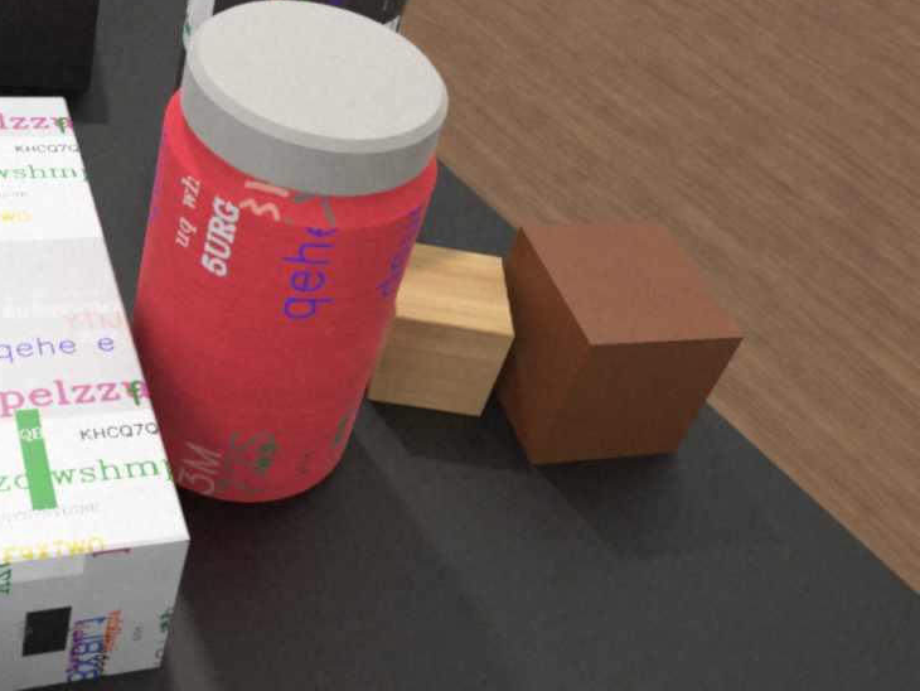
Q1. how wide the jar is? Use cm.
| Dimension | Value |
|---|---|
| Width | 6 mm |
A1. 6 mm can't be right. It looks like about 6 cm.

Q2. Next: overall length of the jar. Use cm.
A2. 12.5 cm

